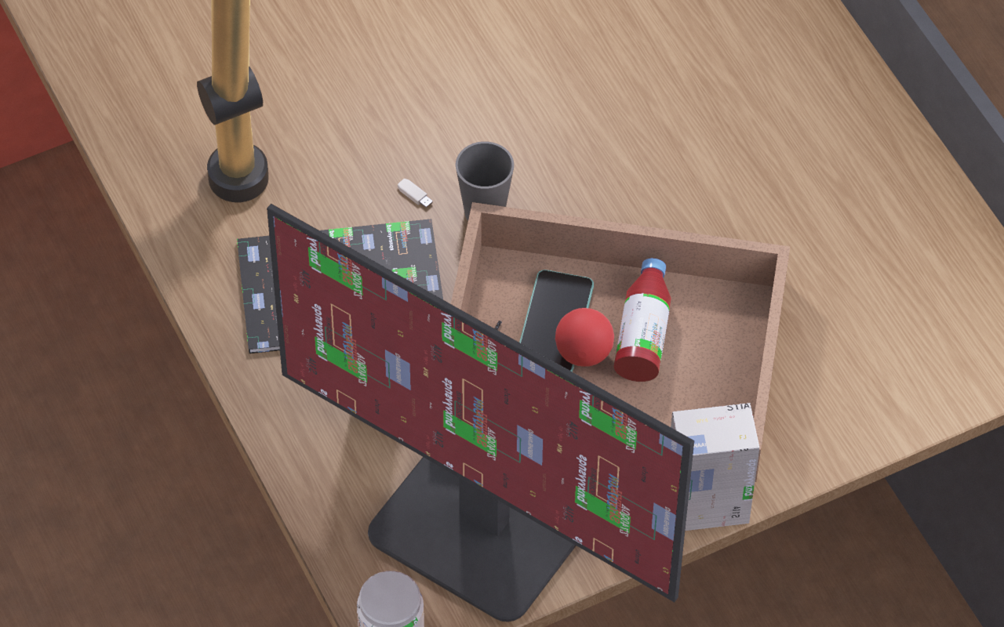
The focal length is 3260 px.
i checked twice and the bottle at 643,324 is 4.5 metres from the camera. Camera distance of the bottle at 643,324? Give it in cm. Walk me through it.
Distance = 450.0 cm, as given
Answer: 450.0 cm
